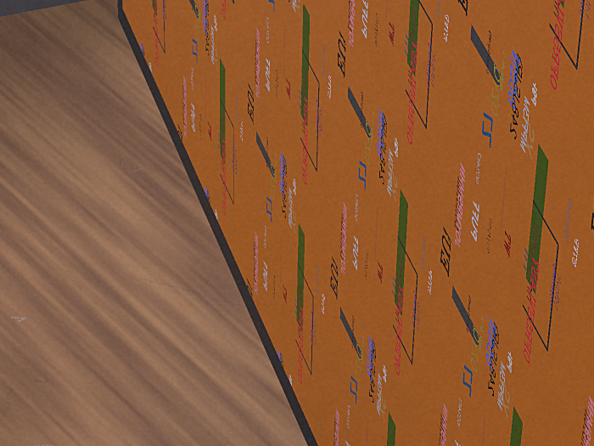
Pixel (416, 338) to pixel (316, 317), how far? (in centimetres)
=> 9.8 cm
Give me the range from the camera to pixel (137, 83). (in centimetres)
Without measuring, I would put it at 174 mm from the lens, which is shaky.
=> 112.7 cm
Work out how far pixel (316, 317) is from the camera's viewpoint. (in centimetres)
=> 81.3 cm
